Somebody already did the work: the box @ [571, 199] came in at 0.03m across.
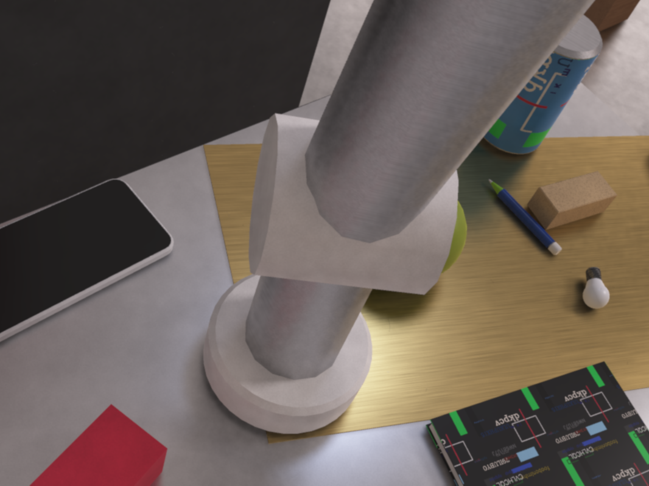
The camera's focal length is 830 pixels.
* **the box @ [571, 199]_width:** 0.03m
